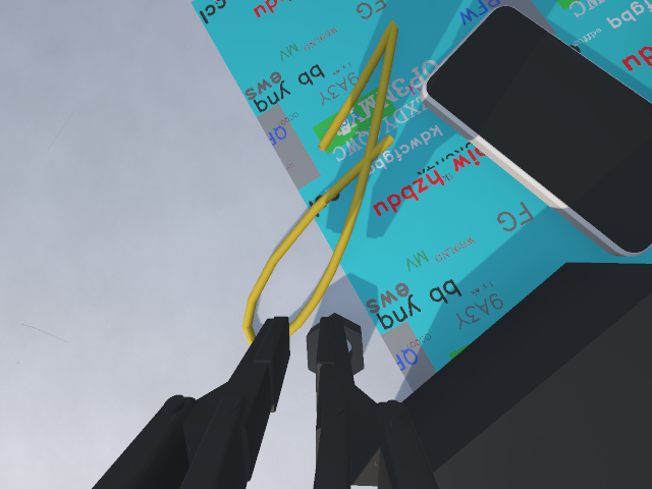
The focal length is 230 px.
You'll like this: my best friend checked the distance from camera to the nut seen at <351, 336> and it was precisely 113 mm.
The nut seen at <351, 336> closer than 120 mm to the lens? yes
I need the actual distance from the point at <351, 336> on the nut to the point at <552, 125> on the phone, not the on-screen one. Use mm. 145 mm
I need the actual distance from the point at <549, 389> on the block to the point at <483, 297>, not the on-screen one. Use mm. I get 48 mm.
